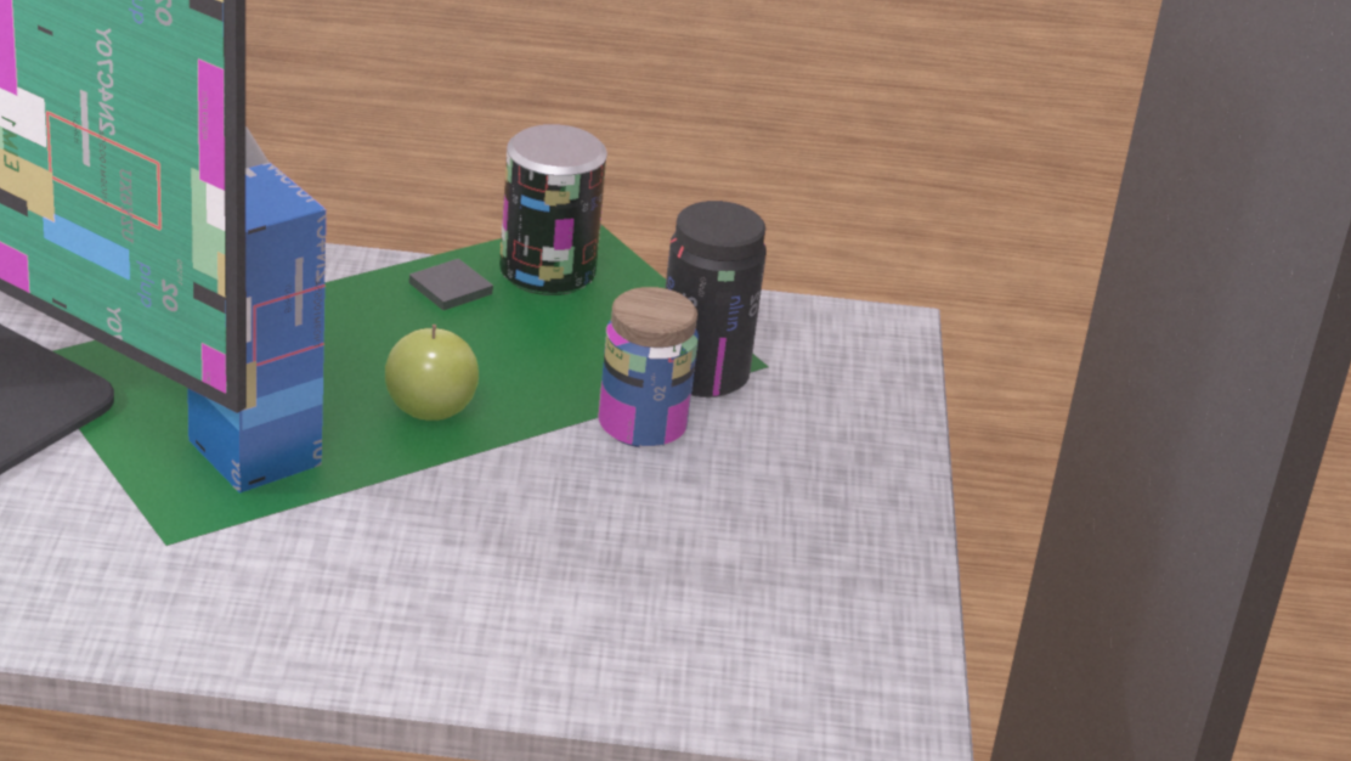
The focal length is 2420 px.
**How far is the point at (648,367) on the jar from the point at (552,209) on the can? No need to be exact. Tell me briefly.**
Looks like 0.2 m.

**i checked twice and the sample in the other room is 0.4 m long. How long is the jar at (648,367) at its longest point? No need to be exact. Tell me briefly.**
That's around 0.1 m.

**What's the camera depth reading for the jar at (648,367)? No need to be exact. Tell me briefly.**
Maybe 1.6 m.

